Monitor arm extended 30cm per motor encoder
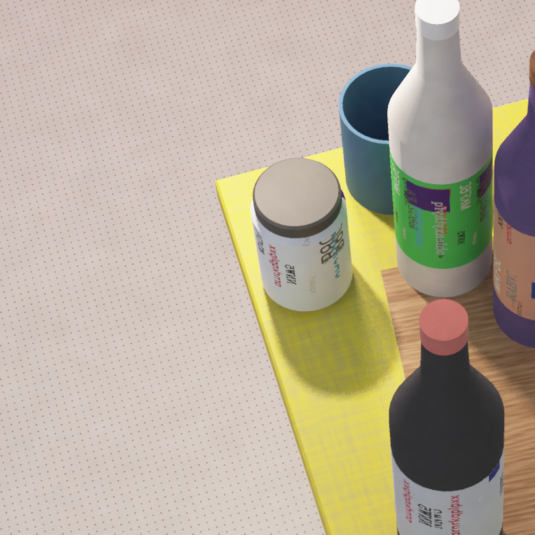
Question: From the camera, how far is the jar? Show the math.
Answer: Actual span ≈ 7.0 cm
Opposite edges: (255, 239), (348, 229)
Span in pixels = sqrt((348 - 255)^2 + (239 - 229)^2) = 94 px
Focal length ≈ 2080 px
Depth = focal length * actual span / span in pixels = 2080 * 7.0 / 94 = 154.9 cm
